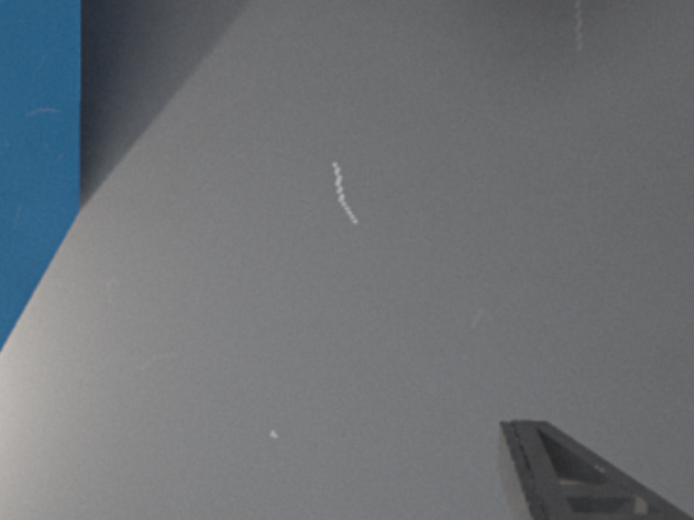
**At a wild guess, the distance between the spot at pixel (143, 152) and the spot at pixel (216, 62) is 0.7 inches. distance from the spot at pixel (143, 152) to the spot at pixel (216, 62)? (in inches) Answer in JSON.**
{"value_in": 0.8}

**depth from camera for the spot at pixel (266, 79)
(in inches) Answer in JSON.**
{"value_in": 6.6}

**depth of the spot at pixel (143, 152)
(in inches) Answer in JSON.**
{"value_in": 6.9}

